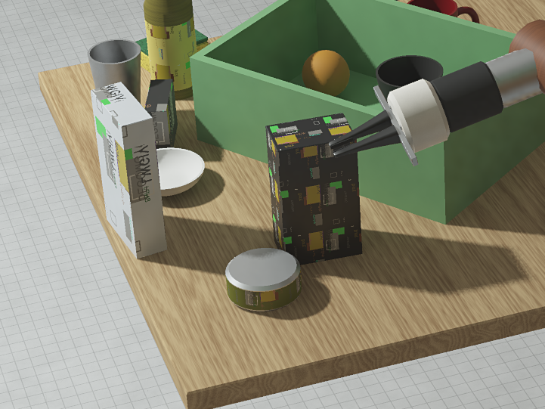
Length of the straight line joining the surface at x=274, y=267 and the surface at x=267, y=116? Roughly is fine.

roughly 0.3m

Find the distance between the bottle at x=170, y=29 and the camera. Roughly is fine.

About 2.7m from the camera.

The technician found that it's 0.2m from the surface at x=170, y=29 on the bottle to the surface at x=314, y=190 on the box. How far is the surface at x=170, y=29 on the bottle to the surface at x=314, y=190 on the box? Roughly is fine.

It's 0.2m, as stated.

